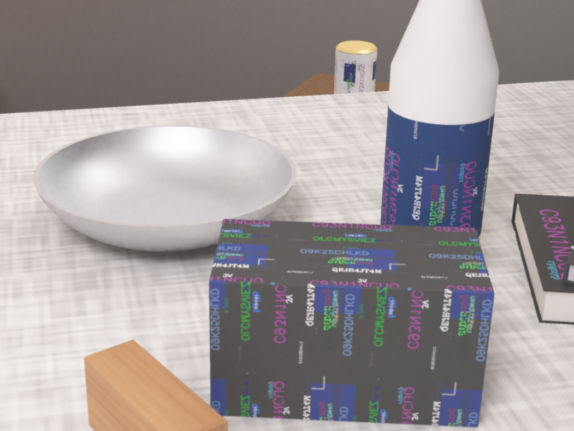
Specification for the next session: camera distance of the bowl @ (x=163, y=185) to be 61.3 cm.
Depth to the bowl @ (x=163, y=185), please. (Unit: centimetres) Its depth is about 74.2 cm.
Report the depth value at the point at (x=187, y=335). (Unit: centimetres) Roughly 56.8 cm from the viewpoint.
